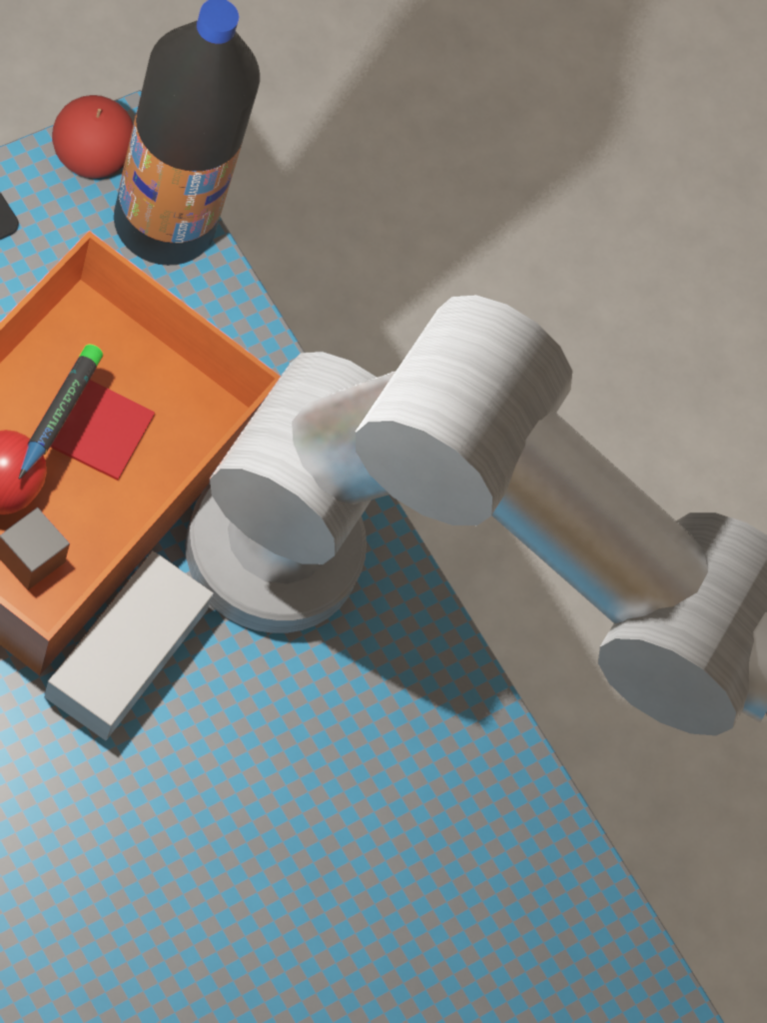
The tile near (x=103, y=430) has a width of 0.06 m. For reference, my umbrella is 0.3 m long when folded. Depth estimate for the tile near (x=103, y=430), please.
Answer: roughly 2.33 m
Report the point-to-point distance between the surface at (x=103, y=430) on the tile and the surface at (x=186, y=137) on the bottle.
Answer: roughly 0.26 m
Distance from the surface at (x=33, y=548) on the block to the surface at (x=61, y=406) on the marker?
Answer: roughly 0.12 m
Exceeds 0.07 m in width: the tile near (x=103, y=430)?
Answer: no
